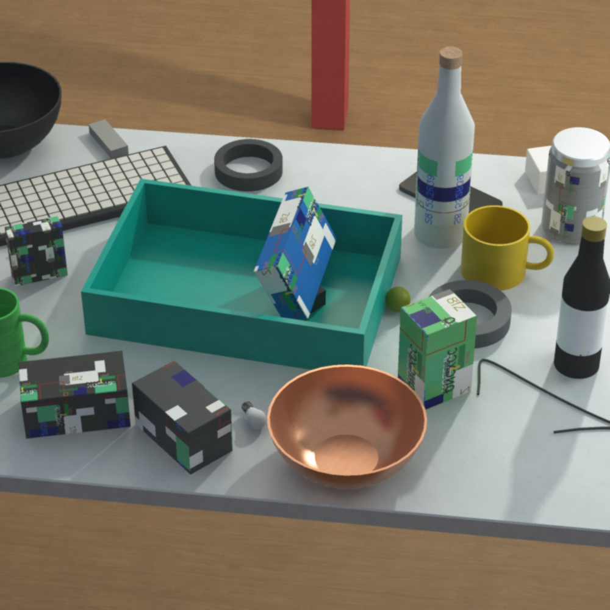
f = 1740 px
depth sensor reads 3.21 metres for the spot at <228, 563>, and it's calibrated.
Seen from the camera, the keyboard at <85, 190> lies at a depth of 2.83 metres.
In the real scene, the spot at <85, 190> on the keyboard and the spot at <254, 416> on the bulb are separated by 0.61 metres, point to point.
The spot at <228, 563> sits 3.21 metres from the camera.
